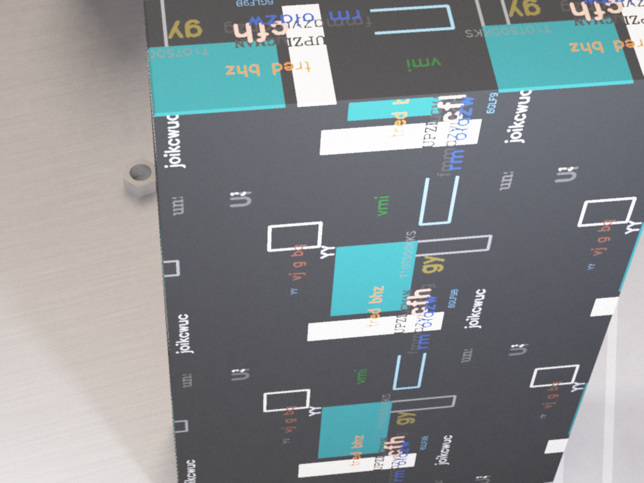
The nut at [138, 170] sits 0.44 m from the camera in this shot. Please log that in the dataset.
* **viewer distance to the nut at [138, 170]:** 0.44 m
